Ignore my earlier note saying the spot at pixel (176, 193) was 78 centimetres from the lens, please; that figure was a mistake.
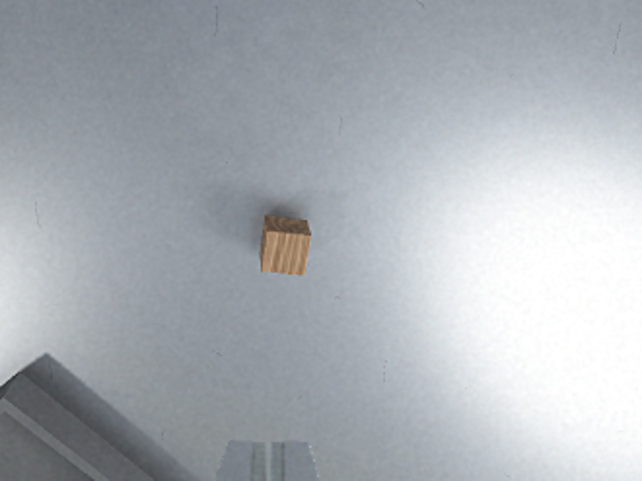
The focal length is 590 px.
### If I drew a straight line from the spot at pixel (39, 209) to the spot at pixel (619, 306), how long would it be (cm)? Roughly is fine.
About 40 centimetres, straight-line.

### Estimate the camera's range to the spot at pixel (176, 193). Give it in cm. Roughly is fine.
Close to 37 centimetres.

